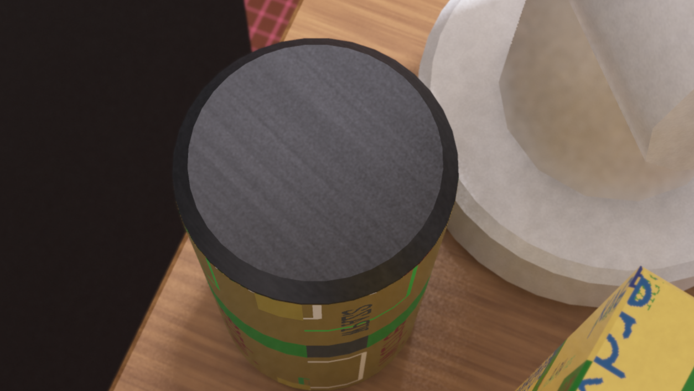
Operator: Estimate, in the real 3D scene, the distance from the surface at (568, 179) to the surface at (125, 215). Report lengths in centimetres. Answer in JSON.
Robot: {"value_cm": 68.7}
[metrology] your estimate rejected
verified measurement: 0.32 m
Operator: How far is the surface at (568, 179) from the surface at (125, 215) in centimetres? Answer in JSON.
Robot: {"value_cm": 32}
